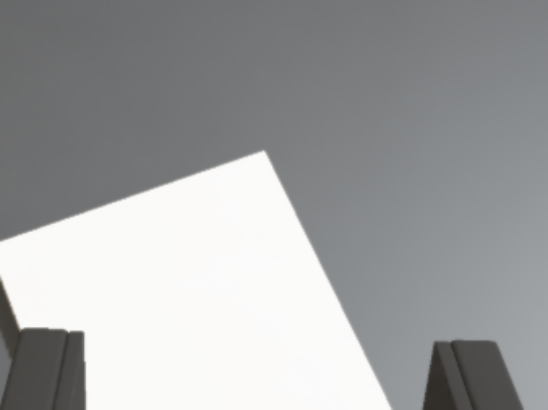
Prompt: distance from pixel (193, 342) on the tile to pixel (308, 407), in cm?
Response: 2.7

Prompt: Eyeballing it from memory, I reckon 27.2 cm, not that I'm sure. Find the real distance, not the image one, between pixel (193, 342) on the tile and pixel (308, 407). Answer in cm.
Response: 2.7

